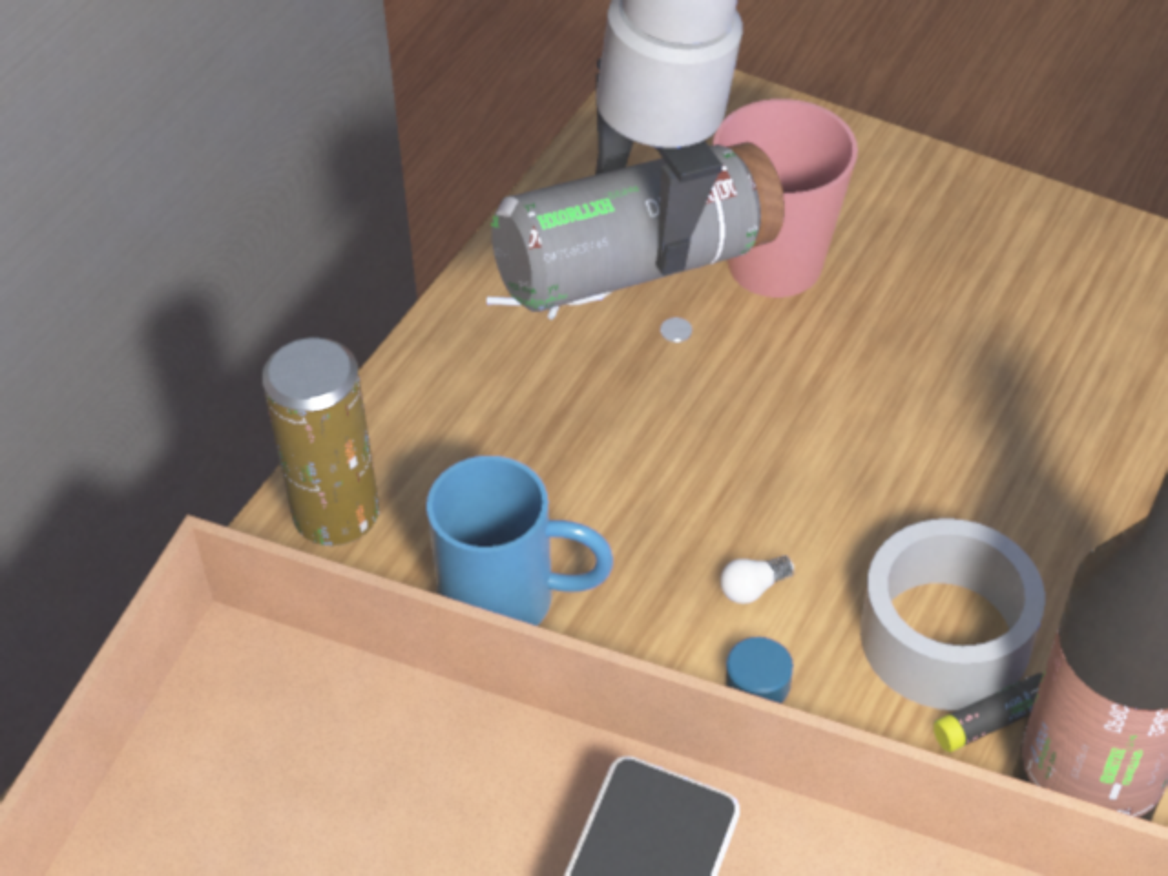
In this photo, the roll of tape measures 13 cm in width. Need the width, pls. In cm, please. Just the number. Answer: 13
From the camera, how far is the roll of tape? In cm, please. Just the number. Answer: 154.7
